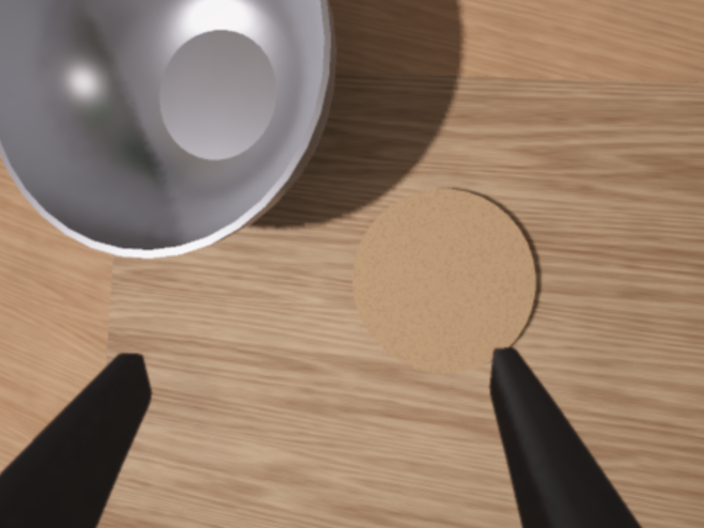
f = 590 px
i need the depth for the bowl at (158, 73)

34.6 cm

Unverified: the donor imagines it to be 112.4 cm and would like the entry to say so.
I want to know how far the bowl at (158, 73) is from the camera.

34.6 cm

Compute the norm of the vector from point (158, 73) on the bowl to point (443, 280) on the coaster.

20.1 cm

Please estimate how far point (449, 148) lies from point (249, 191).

10.7 cm

